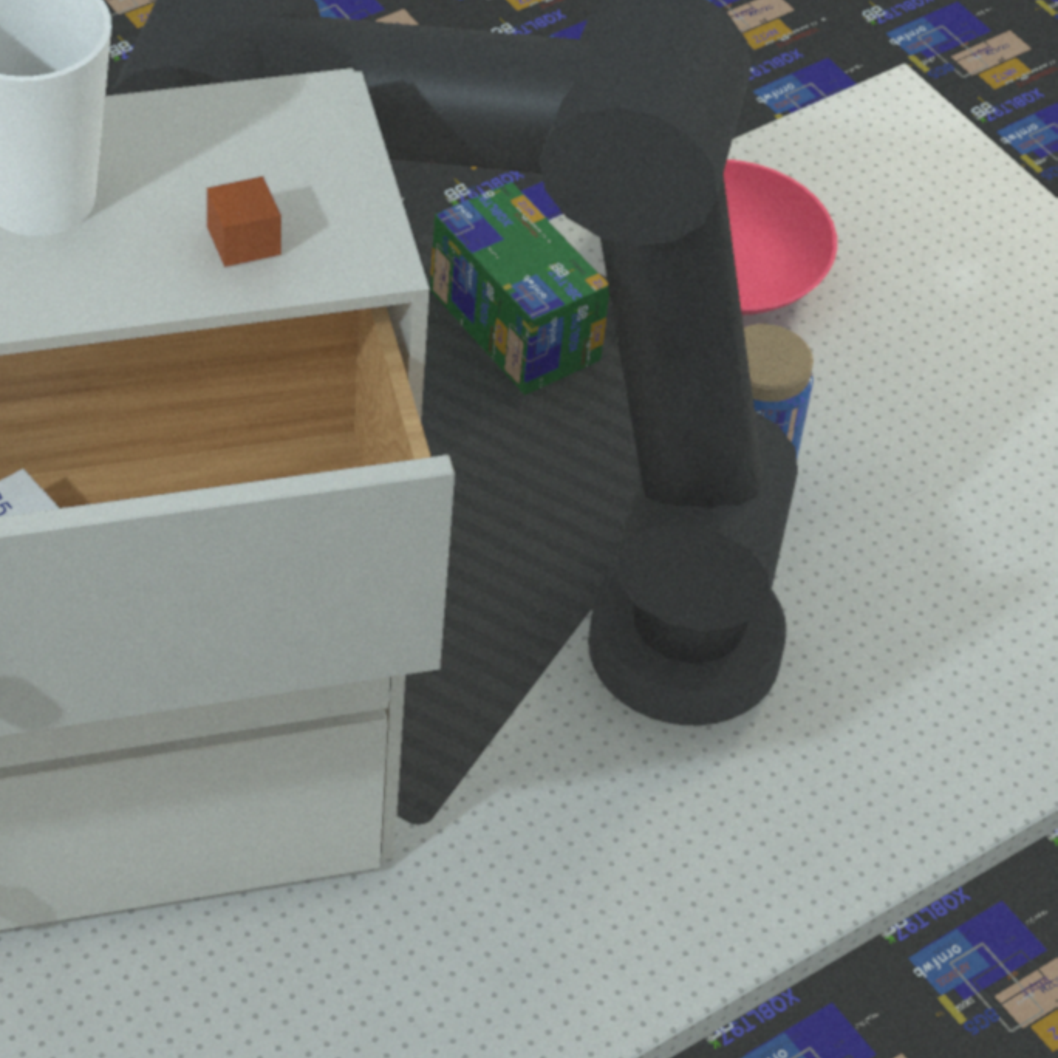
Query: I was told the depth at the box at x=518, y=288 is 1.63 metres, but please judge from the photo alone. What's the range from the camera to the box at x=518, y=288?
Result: 2.03 metres.
